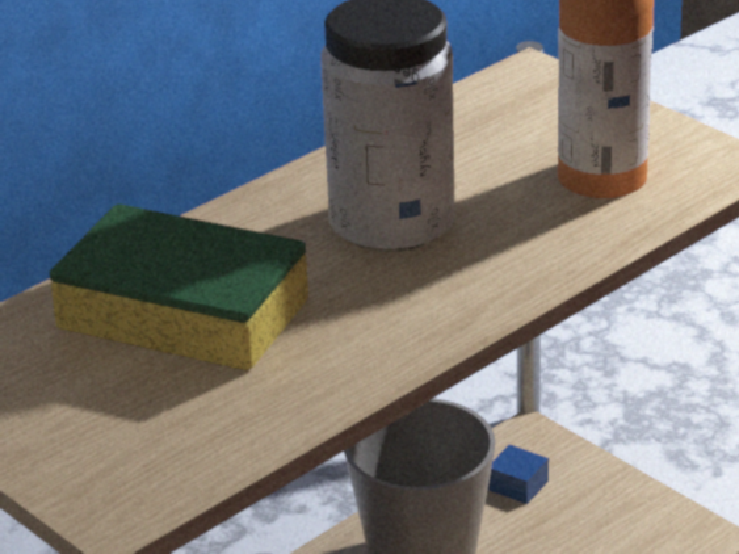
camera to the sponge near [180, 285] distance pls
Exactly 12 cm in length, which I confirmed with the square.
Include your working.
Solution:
Physical size = 12.0 cm (given)
Opposite edges: (58, 262), (298, 310)
Apparent size = √((298 − 58)² + (310 − 262)²) = 245 px
Focal length ≈ 2280 px
Depth = focal length × physical size ÷ apparent size = 2280 × 12.0 ÷ 245 = 111.7 cm
